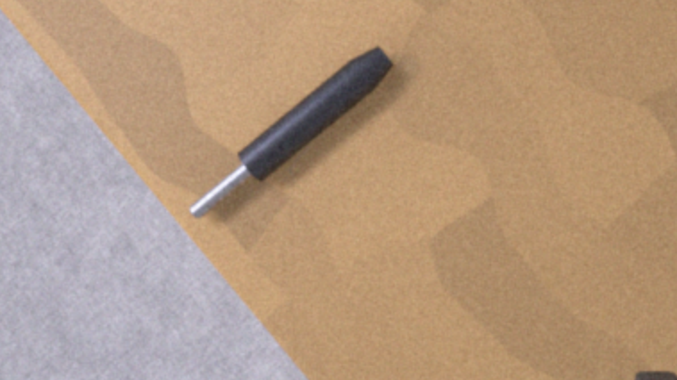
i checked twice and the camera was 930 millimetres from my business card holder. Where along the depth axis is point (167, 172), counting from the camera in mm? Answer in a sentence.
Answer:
The scene depth at point (167, 172) is 162 millimetres.
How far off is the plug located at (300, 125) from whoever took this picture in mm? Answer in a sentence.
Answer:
In camera coordinates, the plug located at (300, 125) has a depth of 147 millimetres.
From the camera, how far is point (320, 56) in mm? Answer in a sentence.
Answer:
The camera sees point (320, 56) at a depth of 156 millimetres.
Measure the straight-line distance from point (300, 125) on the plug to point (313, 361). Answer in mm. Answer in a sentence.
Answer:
Measured in 3D, the distance from point (300, 125) on the plug to point (313, 361) is 56 millimetres.
